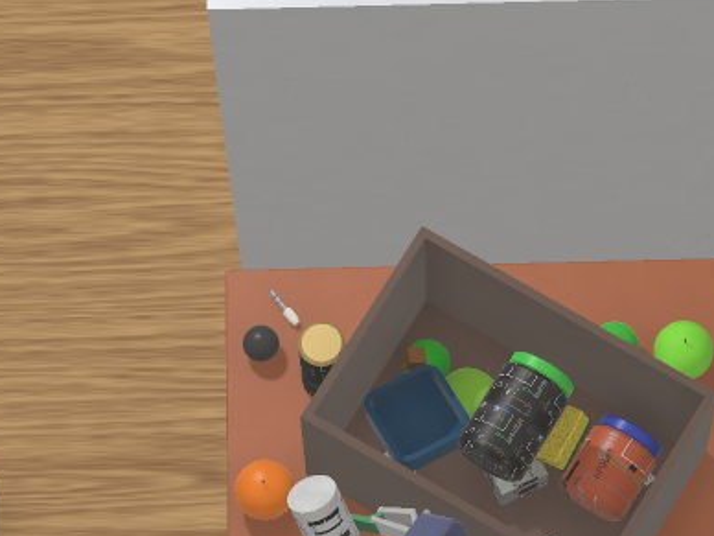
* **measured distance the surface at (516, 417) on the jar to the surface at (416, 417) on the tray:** 0.6 ft
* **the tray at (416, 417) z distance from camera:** 16 ft
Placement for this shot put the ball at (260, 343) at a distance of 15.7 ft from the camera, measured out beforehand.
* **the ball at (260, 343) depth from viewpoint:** 15.7 ft
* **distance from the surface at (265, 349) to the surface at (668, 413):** 1.5 ft
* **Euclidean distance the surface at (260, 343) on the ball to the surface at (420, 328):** 0.6 ft
